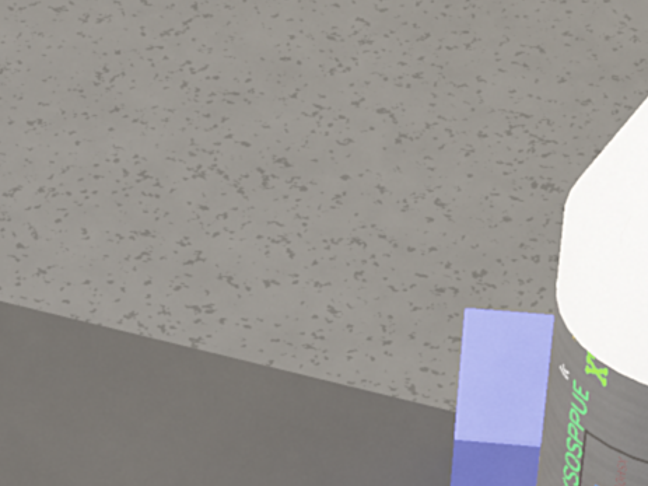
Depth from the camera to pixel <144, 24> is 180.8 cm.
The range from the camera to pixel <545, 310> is 160.4 cm.
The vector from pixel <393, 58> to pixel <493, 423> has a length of 119.1 cm.
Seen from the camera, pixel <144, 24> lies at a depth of 180.8 cm.
